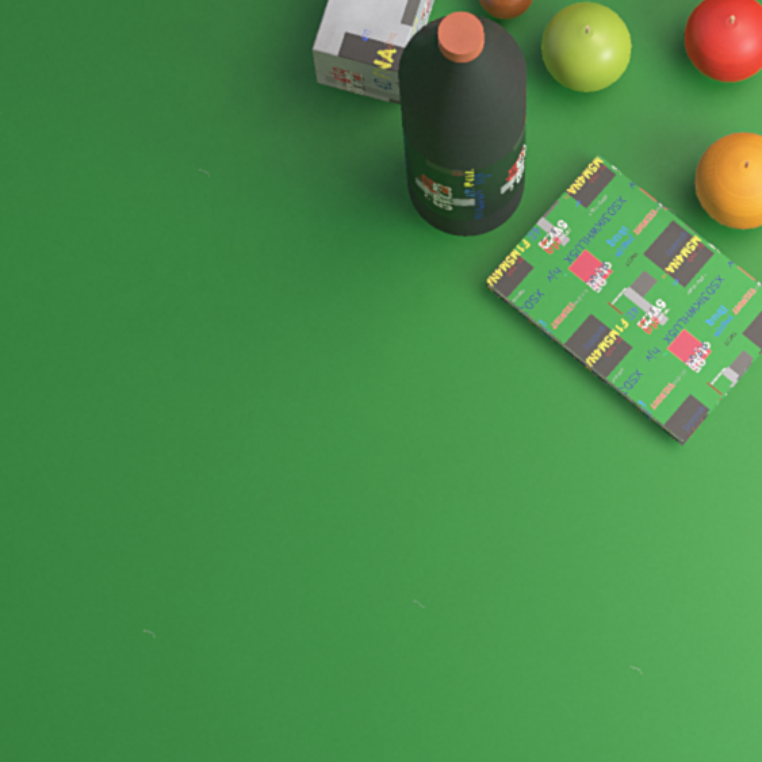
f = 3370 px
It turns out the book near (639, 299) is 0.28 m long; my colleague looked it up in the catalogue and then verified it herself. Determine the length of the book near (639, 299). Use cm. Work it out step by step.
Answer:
True size = 28.0 cm (as stated)
So the length is 28.0 cm.
